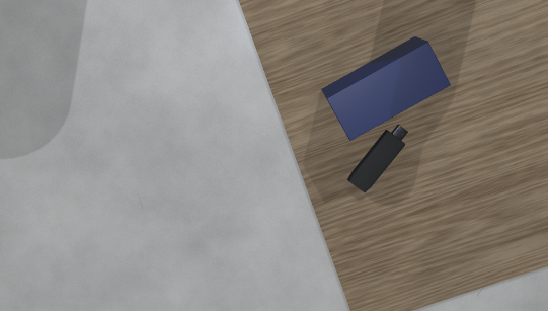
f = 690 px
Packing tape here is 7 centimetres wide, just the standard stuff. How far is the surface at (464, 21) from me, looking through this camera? 41.4 centimetres
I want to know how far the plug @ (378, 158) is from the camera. 42.7 centimetres
